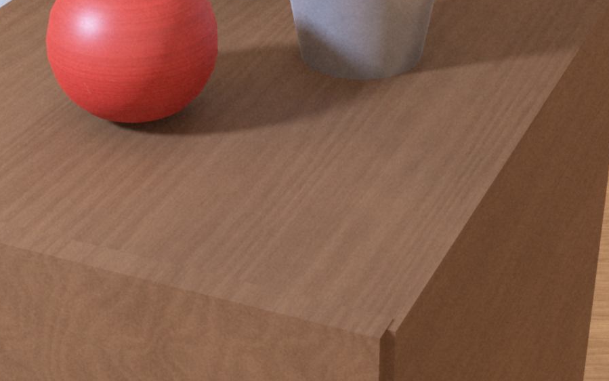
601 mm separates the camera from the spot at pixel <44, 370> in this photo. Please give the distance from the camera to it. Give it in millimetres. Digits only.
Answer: 601
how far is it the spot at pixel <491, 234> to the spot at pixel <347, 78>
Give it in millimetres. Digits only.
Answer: 120
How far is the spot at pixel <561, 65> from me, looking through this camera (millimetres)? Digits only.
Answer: 719
